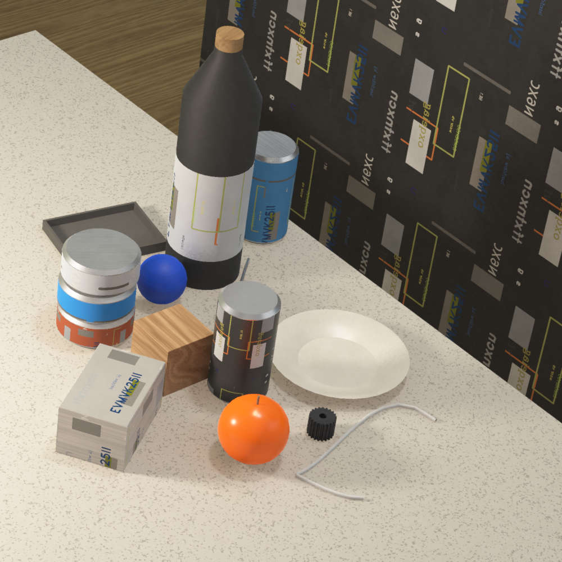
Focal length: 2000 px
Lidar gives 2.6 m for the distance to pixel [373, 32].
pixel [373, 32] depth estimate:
2.6 m
